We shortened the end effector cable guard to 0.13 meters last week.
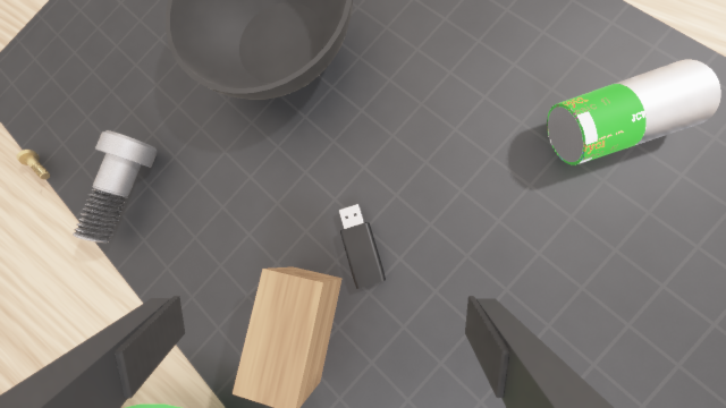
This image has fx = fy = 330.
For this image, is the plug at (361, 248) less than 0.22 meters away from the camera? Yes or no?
Yes
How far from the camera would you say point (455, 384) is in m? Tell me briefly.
Depth: 0.172 meters.
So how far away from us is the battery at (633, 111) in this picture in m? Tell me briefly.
About 0.15 meters from the camera.
